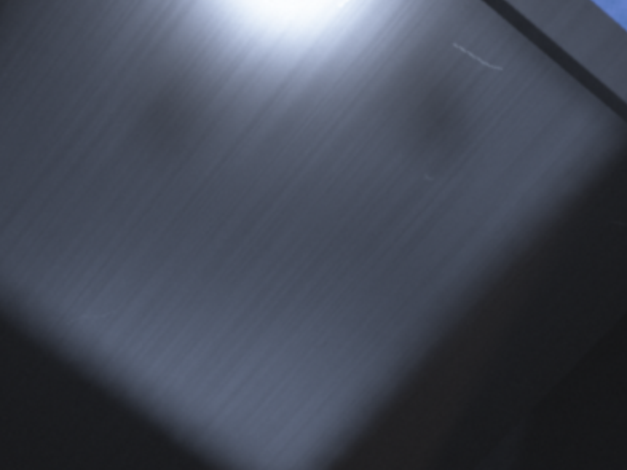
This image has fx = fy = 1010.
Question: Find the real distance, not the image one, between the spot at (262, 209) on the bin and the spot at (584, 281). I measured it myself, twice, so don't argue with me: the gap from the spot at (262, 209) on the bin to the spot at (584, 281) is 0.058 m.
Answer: 0.058 m

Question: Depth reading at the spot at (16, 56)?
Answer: Around 0.164 m

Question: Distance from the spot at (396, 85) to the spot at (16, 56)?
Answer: Around 0.063 m

